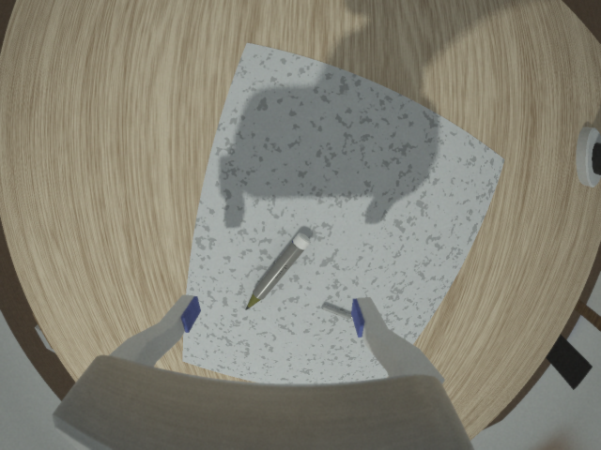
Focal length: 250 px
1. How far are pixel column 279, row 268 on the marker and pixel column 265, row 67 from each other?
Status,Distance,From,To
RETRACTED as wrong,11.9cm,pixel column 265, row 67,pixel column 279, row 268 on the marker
Straight line: 15.8cm.
